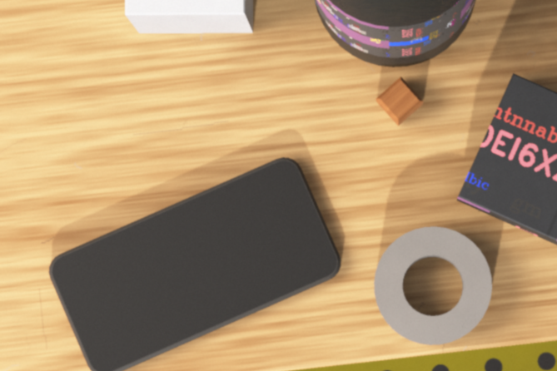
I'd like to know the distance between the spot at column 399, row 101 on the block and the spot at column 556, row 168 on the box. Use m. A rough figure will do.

0.1 m

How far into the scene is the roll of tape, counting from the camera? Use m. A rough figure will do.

1.3 m

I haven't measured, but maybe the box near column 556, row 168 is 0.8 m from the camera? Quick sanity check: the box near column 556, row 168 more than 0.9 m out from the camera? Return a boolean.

true

